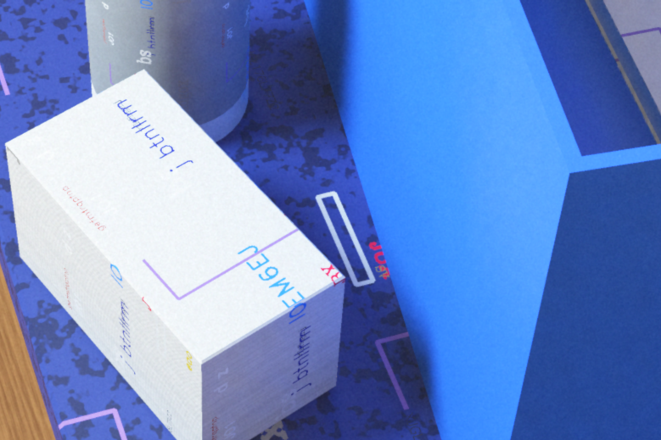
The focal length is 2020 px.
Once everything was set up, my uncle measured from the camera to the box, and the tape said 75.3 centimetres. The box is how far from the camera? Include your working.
Depth = 75.3 cm (as stated)
No estimate is needed, so the answer is 75.3 cm.
